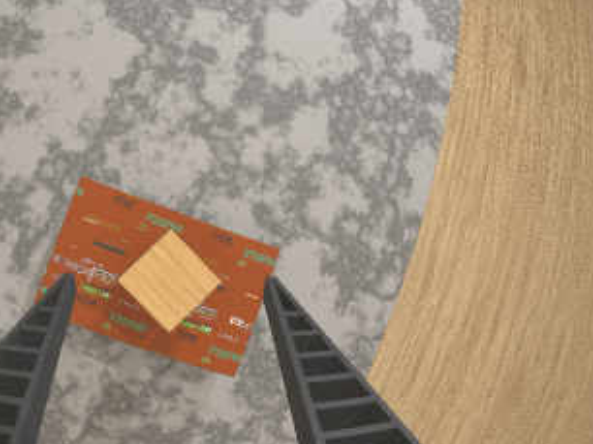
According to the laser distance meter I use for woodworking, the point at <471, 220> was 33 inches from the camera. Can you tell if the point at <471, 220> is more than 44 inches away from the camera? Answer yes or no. no
